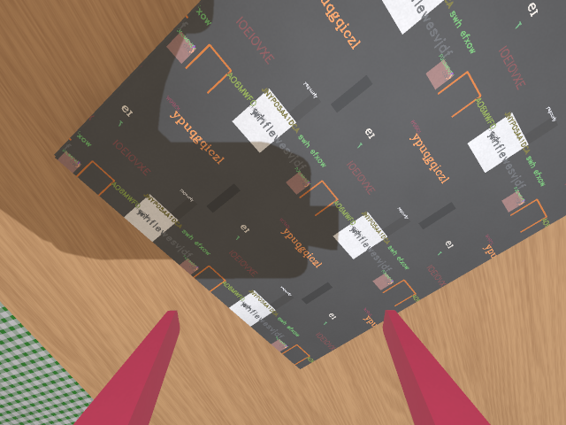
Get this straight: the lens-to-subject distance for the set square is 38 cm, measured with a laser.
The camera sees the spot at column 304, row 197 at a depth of 14.4 cm.
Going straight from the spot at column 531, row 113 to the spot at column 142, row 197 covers 15.5 cm.
